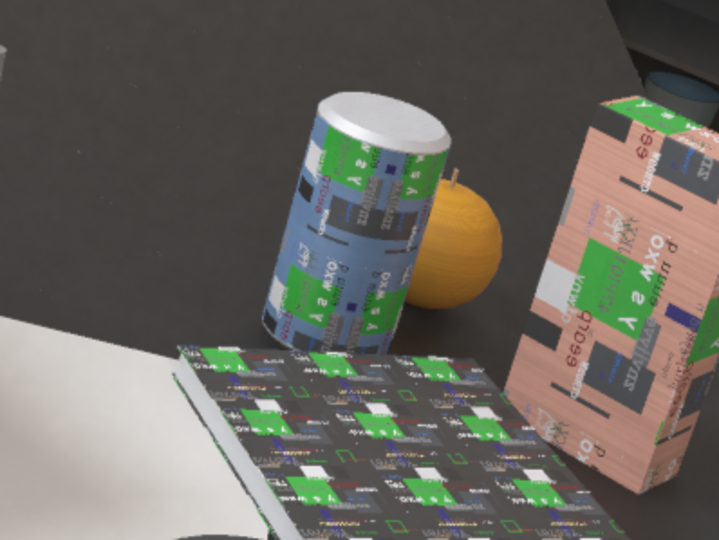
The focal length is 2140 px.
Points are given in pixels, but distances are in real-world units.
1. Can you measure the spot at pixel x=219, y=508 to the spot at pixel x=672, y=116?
28.6 cm
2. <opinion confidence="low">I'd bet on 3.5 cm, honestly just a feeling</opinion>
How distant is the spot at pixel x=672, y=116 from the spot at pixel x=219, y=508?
28.6 cm
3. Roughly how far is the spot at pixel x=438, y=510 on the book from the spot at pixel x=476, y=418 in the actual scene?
9.9 cm
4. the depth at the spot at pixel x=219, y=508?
89.6 cm
